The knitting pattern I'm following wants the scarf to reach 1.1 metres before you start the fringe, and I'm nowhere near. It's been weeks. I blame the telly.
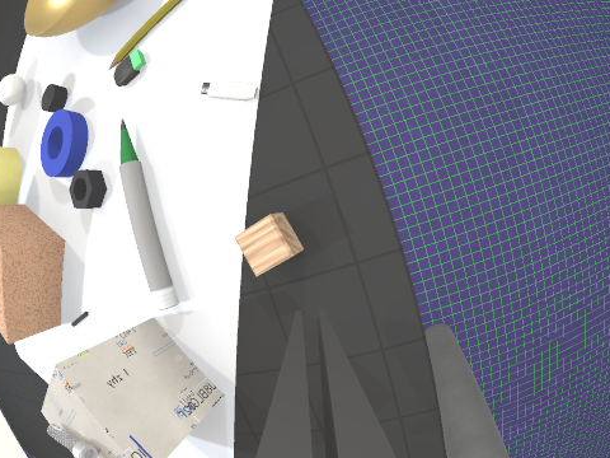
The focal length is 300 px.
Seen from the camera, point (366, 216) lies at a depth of 0.169 metres.
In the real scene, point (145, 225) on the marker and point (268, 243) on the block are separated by 0.096 metres, point to point.
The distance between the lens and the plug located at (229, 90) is 0.176 metres.
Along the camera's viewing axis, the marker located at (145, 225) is 0.189 metres out.
